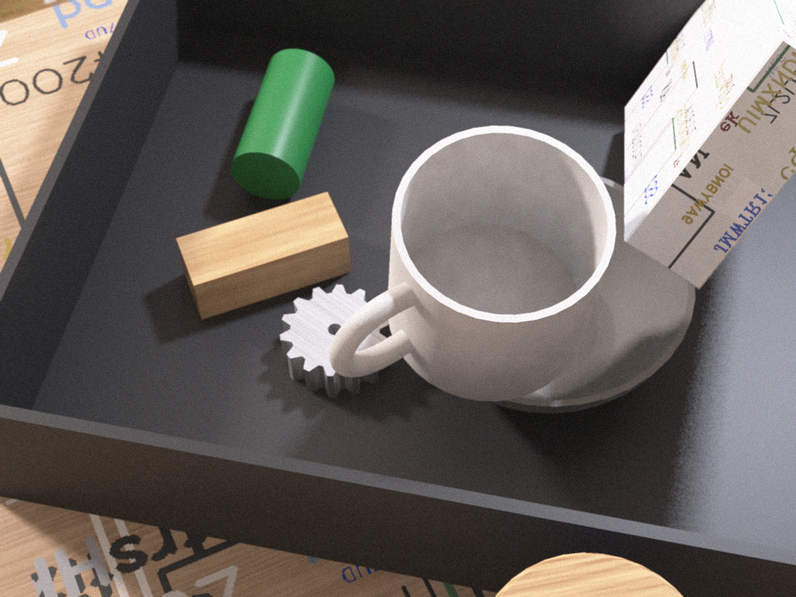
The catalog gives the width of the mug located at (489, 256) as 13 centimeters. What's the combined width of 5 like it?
65 centimeters
